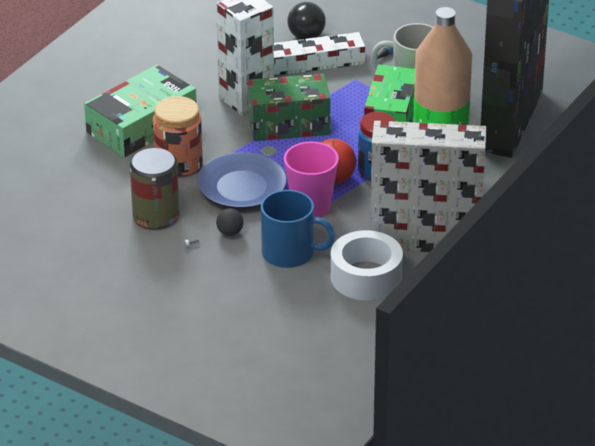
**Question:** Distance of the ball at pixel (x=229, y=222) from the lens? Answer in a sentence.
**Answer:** The camera is separated from the ball at pixel (x=229, y=222) by 12.6 feet.

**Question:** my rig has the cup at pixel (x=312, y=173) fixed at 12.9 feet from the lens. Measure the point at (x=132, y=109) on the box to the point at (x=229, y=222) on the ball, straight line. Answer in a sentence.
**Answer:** Between the point at (x=132, y=109) on the box and the point at (x=229, y=222) on the ball, the distance is 1 foot.

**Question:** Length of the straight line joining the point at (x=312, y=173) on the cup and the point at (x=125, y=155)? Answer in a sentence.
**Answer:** In the real scene, the point at (x=312, y=173) on the cup and the point at (x=125, y=155) are separated by 1.1 feet, point to point.

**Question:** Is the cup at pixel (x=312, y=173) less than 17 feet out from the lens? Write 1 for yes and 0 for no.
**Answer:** 1

